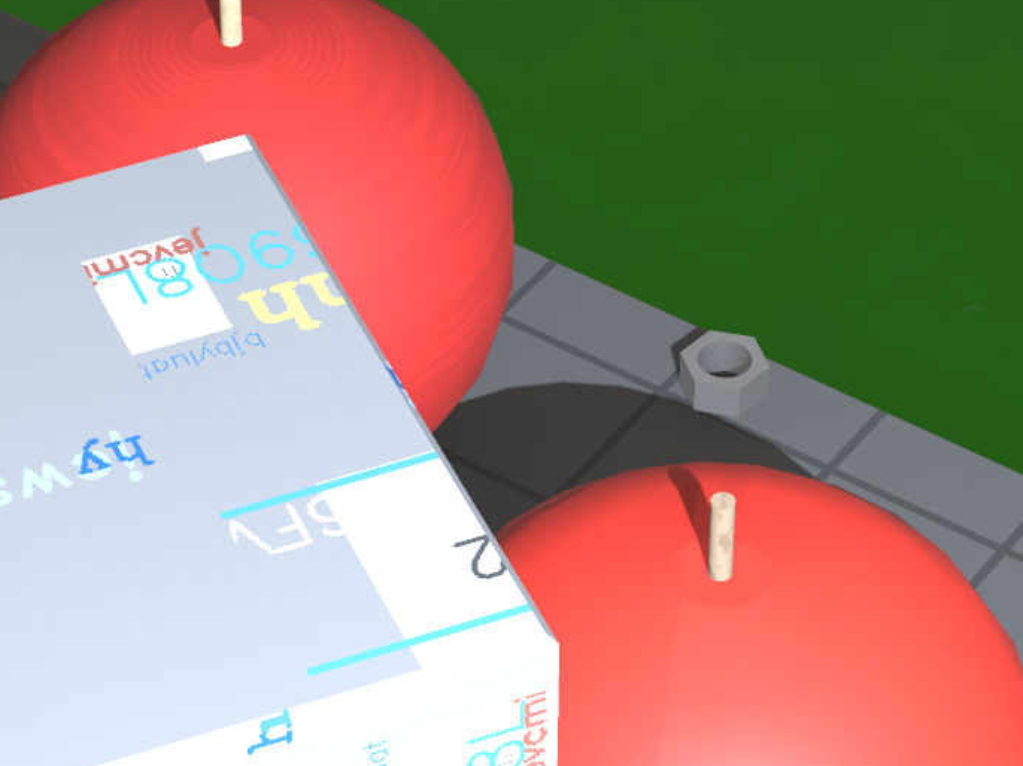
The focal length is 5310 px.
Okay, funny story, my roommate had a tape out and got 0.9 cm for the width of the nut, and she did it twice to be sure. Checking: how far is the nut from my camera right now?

55 cm

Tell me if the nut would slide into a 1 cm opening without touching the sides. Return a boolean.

True

